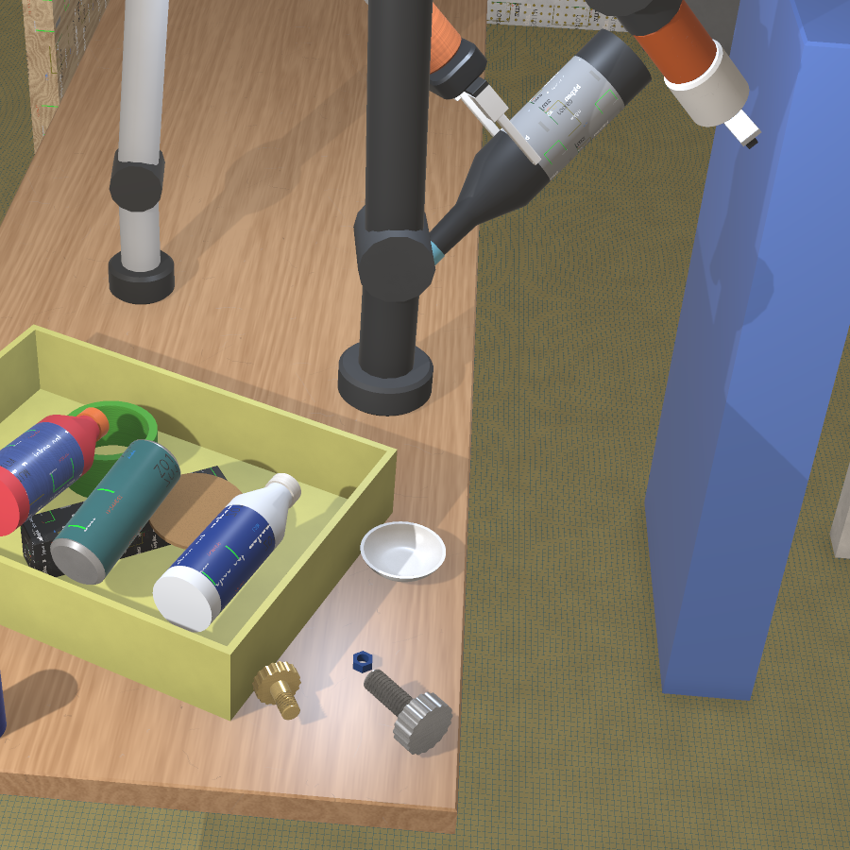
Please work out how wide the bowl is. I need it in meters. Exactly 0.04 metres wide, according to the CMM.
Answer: 0.04 metres
